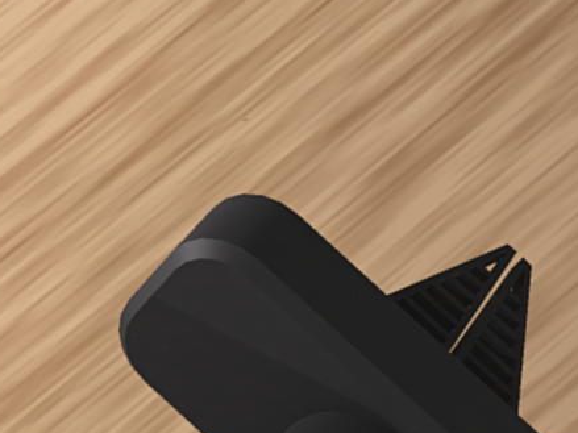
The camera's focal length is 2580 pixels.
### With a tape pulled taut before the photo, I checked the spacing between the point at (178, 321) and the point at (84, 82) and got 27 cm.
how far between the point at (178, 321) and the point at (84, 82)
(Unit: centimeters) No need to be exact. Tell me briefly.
It's 27 cm, as stated.

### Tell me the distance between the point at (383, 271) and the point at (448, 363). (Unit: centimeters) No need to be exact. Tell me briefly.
25 cm

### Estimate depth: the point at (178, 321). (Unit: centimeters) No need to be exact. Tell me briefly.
It's 56 cm away.

